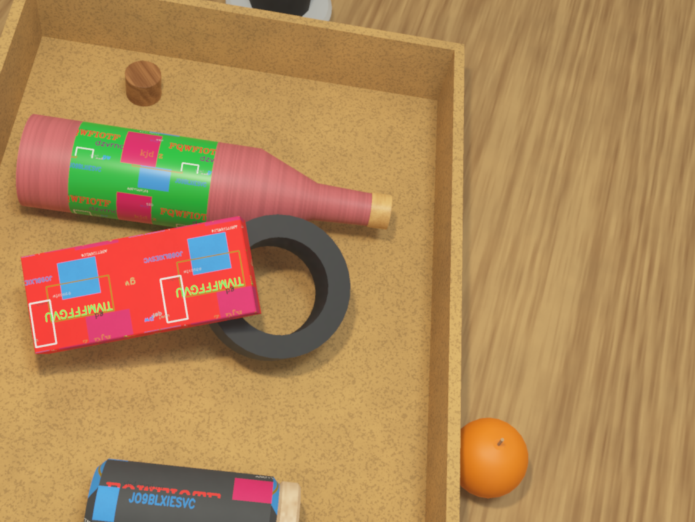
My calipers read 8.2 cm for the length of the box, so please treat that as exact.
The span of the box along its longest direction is 8.2 cm.
